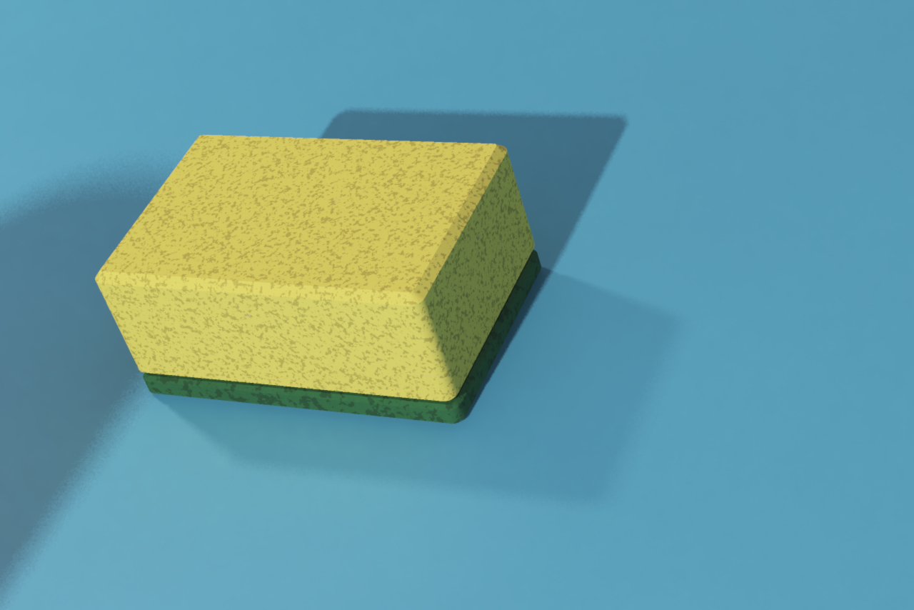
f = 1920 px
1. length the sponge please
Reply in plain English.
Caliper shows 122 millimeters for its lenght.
The longest visible dimension of the sponge is 122 millimeters.
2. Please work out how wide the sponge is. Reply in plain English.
The physical width of the sponge comes out to 79 millimeters.
